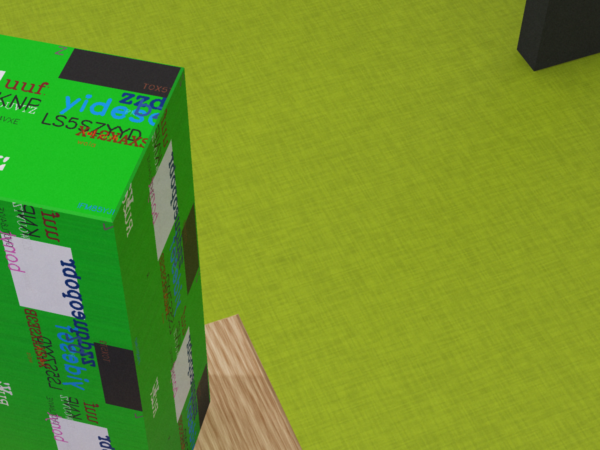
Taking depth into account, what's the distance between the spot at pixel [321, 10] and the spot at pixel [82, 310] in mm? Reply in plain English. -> The distance is about 1712 mm.
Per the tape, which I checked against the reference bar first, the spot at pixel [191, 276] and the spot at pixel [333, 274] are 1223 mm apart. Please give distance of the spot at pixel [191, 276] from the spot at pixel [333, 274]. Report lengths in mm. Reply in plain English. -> It's 1223 mm, as stated.
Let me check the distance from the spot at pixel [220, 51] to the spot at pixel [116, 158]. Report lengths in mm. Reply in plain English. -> I get 1638 mm.
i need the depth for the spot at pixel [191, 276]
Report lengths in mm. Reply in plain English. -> 486 mm.
